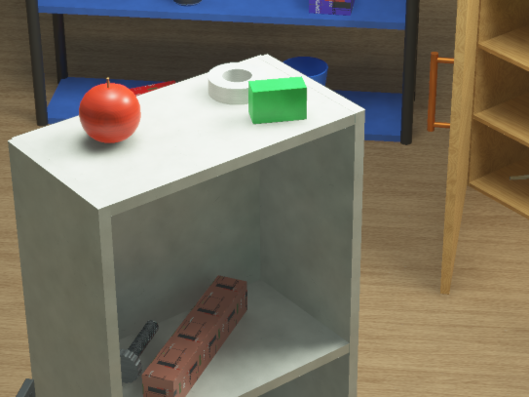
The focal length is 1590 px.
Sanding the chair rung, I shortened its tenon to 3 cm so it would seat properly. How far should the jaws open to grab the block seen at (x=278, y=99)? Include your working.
Distance from the camera ~ 162.2 cm
Edge pixels: (249, 102), (306, 97)
Size in pixels = sqrt((306 - 249)**2 + (102 - 97)**2) = 57 px
True size = distance from the camera * size in pixels / focal length = 162.2 * 57 / 1590 = 5.8 cm
